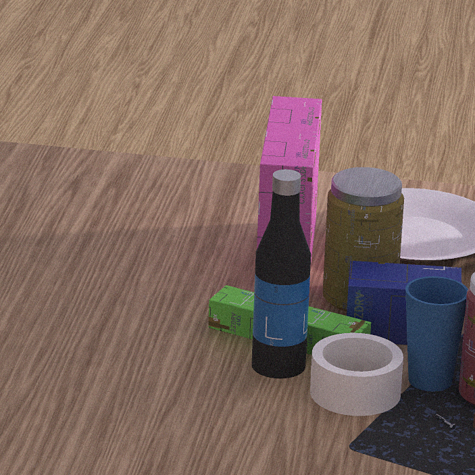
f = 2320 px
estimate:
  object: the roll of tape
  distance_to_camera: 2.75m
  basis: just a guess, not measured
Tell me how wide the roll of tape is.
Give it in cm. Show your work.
Depth ≈ 247.9 cm
Edges: (310, 372), (401, 376)
Size in pixels = √((401 − 310)² + (376 − 372)²) = 91 px
Real size = depth × size in pixels / focal length = 247.9 × 91 / 2320 = 9.7 cm
